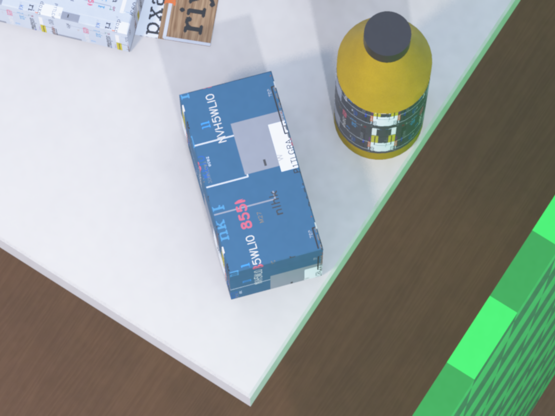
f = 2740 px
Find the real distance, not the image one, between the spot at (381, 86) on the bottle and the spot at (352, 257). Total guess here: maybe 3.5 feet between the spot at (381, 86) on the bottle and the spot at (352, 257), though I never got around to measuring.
3.4 feet
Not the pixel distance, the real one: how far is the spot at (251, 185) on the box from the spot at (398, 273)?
3.3 feet
